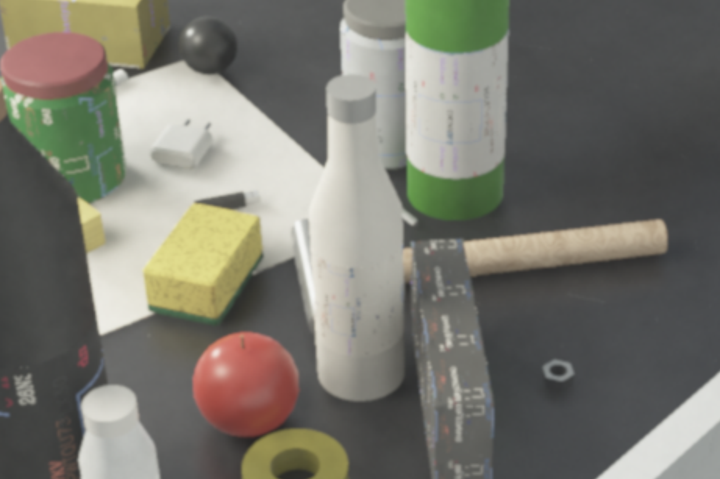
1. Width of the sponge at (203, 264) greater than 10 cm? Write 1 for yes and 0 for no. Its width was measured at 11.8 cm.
1
